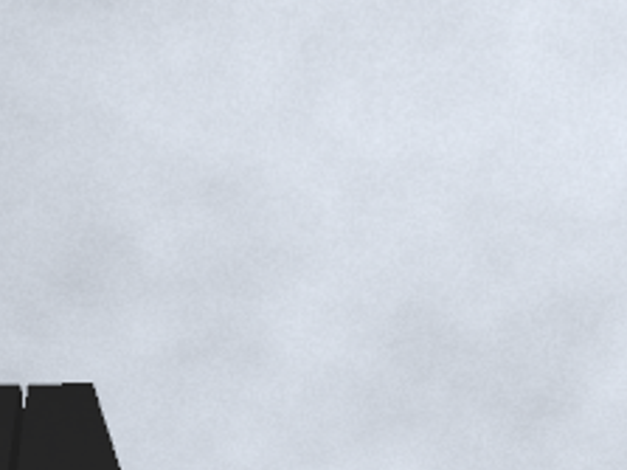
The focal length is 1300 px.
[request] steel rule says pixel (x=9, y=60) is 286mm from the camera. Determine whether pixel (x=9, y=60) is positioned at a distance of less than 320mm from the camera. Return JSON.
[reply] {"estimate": true}
